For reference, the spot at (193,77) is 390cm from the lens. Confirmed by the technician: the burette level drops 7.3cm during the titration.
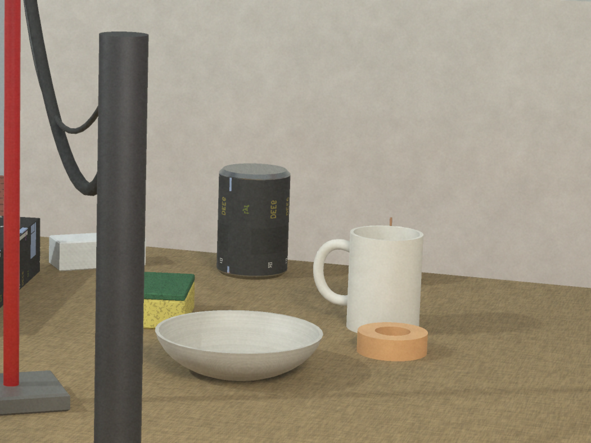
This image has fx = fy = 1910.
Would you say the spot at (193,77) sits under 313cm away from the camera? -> no
